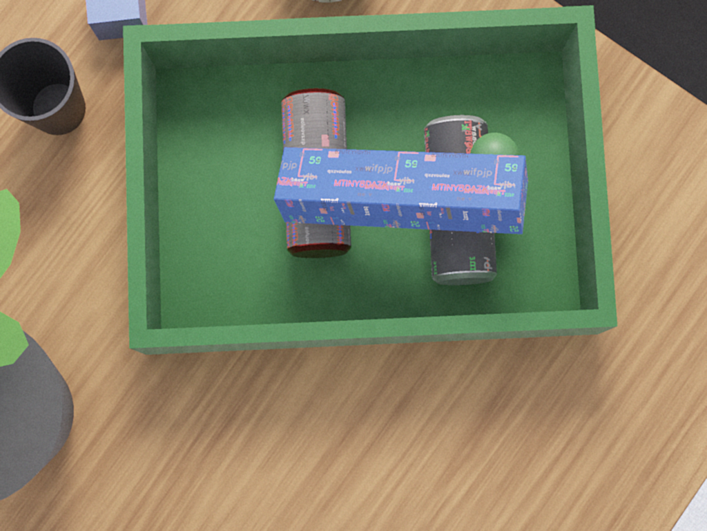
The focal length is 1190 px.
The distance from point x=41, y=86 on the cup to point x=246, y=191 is 19.9 centimetres.
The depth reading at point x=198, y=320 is 99.8 centimetres.
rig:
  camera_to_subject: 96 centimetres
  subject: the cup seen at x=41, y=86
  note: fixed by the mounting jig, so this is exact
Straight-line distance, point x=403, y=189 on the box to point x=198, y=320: 20.9 centimetres.
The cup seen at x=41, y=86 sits 96 centimetres from the camera.
